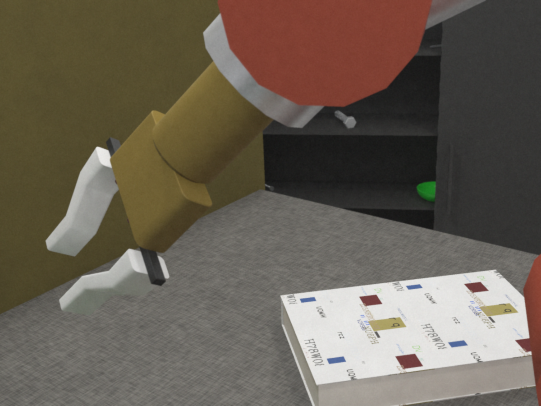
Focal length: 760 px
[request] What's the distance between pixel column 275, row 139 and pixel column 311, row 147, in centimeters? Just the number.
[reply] 9.3
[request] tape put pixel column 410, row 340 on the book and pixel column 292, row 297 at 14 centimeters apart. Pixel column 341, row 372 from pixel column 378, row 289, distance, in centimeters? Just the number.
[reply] 15.7
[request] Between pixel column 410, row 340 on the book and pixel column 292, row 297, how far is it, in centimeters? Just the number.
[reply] 14
